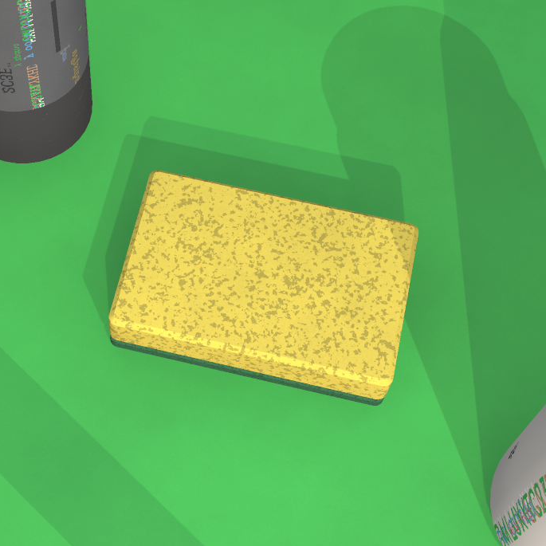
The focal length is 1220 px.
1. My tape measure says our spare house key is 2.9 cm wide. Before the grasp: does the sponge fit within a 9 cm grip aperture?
Yep.
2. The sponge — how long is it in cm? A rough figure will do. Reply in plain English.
11 cm end to end.
